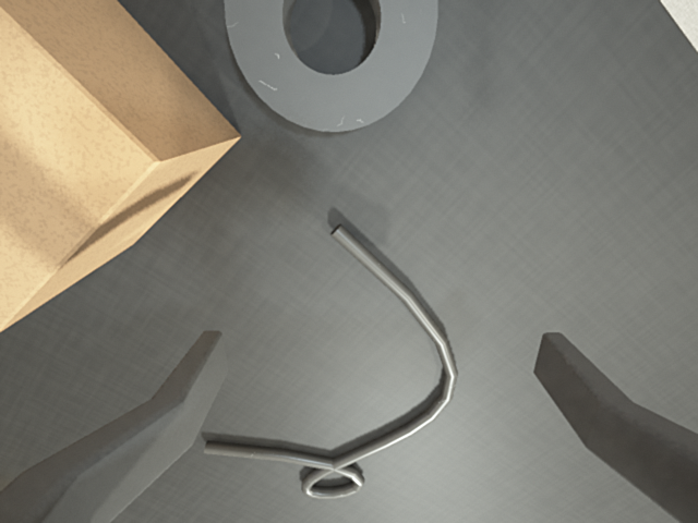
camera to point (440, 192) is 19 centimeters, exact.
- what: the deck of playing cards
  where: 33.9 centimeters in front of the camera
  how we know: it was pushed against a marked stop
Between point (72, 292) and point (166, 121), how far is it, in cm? Straight line: 15.2 cm.
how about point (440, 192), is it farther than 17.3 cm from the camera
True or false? True.
